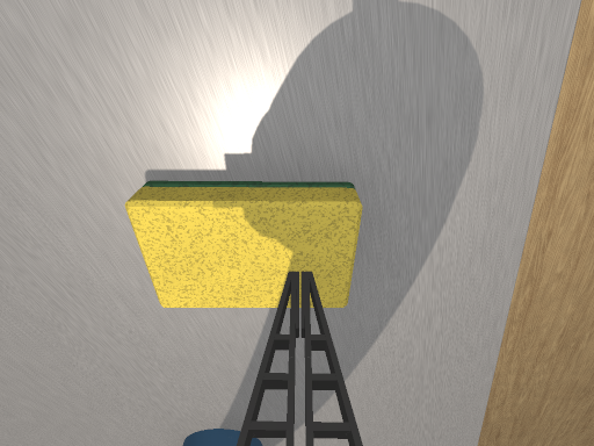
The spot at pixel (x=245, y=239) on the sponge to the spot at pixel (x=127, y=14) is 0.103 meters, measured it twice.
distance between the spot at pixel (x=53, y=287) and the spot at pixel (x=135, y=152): 0.124 meters
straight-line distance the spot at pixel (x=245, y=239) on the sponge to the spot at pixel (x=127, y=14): 0.103 meters
